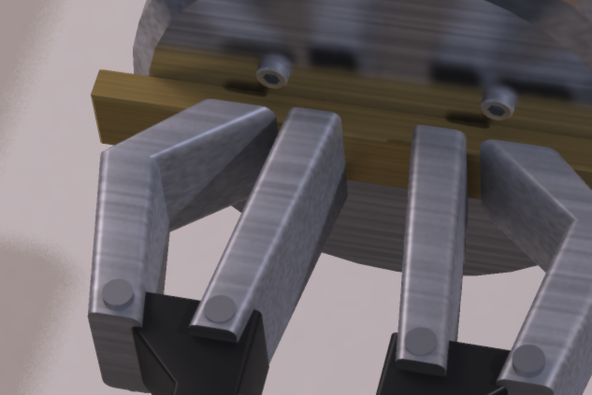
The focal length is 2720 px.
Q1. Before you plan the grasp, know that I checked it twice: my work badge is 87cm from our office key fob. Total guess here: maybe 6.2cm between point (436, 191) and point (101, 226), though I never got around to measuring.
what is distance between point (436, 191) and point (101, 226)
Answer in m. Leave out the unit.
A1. 0.049

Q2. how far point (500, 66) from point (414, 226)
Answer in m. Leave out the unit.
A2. 0.027

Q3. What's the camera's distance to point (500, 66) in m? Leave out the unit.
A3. 0.394

